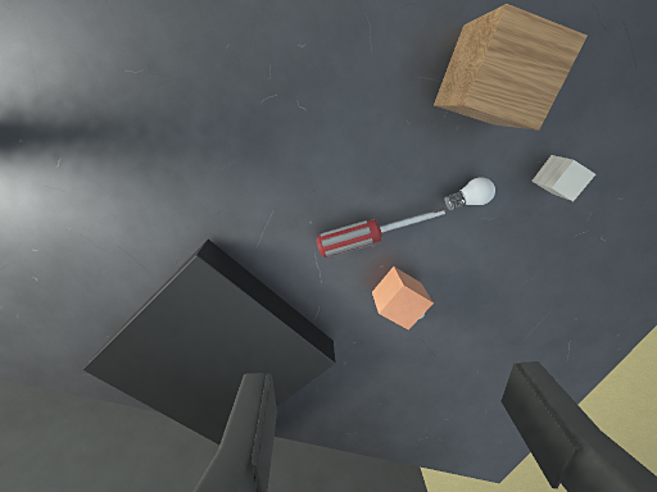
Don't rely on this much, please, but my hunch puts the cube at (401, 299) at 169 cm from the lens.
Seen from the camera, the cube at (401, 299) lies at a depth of 29.6 cm.
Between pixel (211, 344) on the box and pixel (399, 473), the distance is 57.8 cm.
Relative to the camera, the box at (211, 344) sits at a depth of 30.7 cm.
